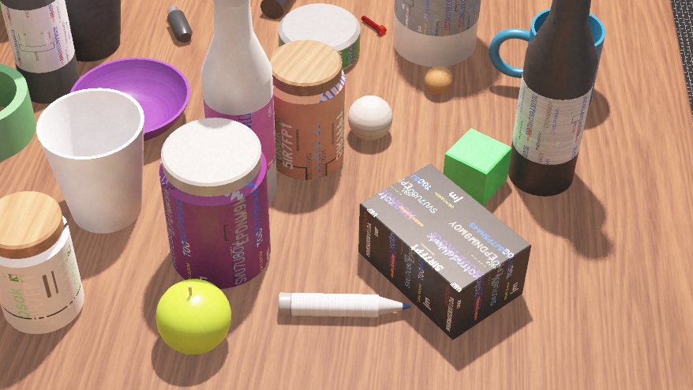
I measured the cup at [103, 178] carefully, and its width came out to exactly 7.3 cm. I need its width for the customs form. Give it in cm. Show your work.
True size: about 7.3 cm (your figure)
There's nothing to calculate: the width is 7.3 cm.
